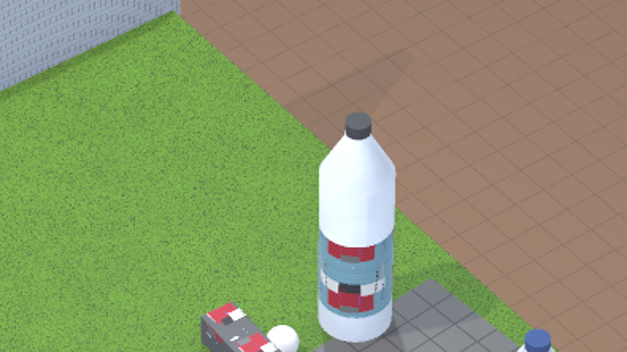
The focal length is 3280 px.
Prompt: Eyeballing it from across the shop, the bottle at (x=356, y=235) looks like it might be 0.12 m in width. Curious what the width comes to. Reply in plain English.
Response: Something like 0.08 m.

